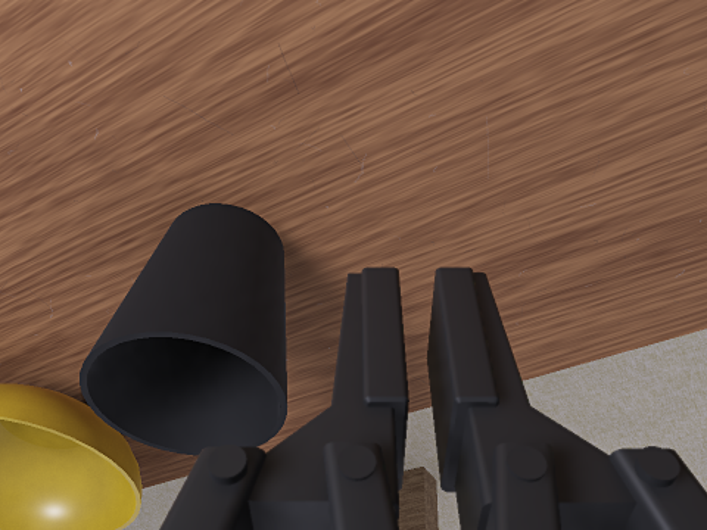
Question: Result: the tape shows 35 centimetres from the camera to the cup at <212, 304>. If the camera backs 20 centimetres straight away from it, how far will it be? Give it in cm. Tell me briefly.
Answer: It works out to 55 centimetres.

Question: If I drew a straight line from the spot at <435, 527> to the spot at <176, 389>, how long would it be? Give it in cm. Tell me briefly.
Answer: It comes to 185.3 centimetres.

